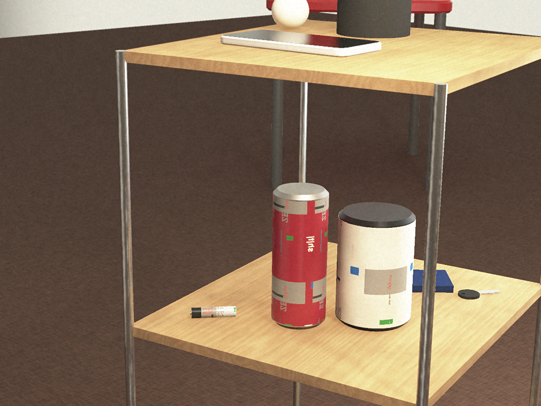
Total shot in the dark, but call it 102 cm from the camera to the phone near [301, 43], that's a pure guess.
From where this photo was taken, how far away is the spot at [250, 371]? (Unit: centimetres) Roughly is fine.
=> 152 cm
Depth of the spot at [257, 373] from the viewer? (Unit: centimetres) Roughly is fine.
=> 151 cm
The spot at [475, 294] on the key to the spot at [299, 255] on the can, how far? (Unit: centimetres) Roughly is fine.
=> 22 cm
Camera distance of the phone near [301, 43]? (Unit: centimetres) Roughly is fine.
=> 91 cm
